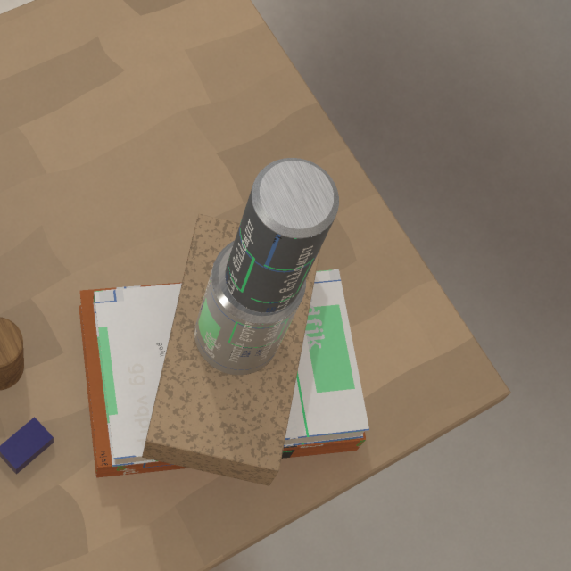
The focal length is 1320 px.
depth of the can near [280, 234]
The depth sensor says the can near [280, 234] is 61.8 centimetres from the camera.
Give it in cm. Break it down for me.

Depth ≈ 61.8 cm (given)
No estimate is needed, so the answer is 61.8 cm.
